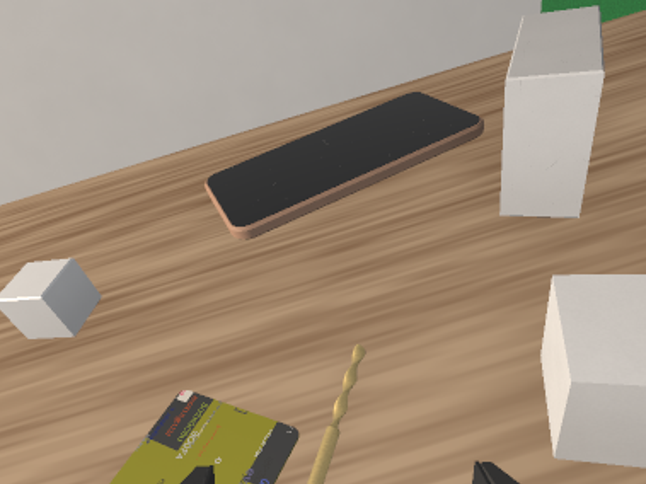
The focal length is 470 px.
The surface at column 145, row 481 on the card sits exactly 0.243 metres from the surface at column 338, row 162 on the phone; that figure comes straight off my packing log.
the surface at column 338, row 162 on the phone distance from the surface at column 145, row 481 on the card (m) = 0.243
